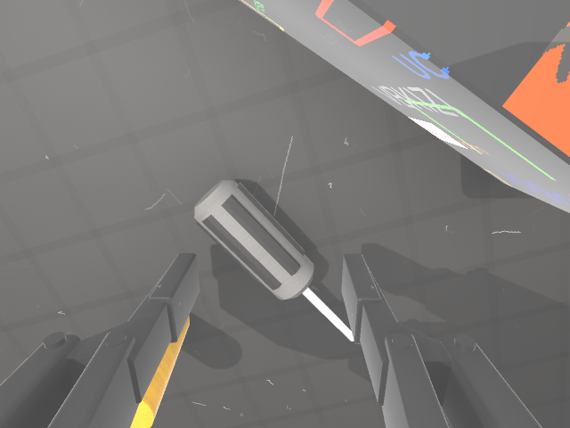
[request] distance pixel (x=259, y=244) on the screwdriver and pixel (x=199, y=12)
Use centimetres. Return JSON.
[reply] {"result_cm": 8.3}
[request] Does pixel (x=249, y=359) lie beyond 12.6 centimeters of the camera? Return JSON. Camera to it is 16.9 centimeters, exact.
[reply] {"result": true}
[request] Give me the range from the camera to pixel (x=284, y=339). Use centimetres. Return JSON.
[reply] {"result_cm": 16.5}
